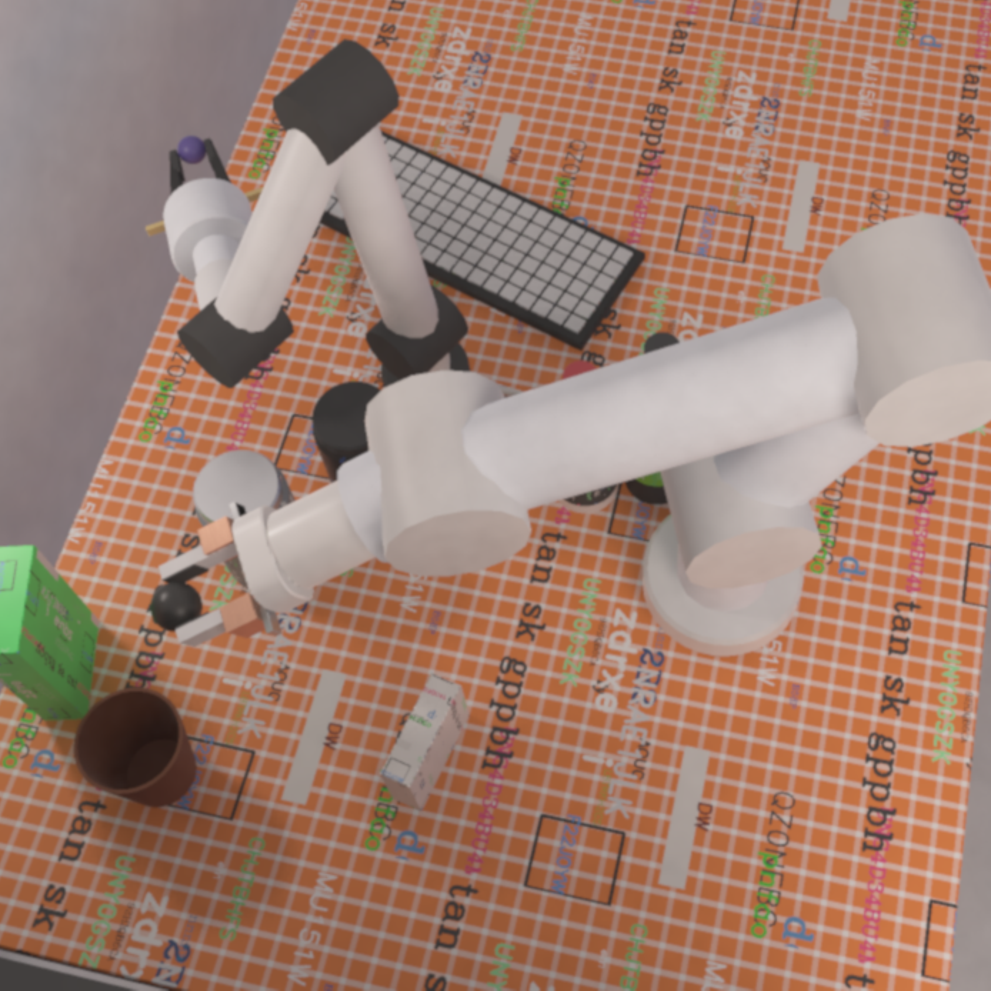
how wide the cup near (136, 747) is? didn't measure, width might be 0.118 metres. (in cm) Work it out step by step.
Depth ~ 119.0 cm
Edge pixels: (80, 724), (195, 763)
Size in pixels = sqrt((195 - 80)**2 + (763 - 724)**2) = 121 px
Focal length ~ 1450 px
Actual size = depth * size in pixels / focal length = 119.0 * 121 / 1450 = 9.9 cm
